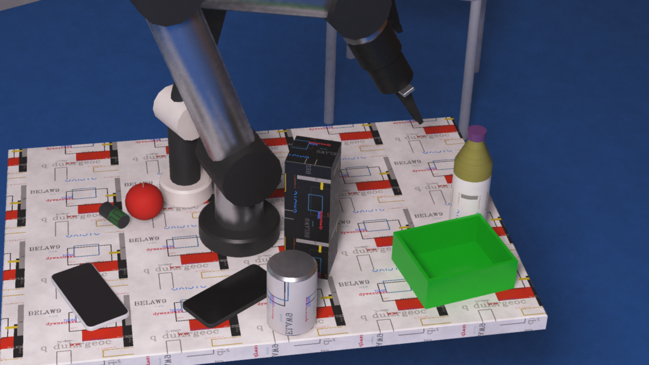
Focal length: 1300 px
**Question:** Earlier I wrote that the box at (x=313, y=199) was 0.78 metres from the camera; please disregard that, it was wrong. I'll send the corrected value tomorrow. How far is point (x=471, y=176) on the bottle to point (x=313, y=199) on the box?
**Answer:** 0.27 metres

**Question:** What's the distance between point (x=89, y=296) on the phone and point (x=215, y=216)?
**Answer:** 0.25 metres

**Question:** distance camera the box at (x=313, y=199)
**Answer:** 1.95 metres

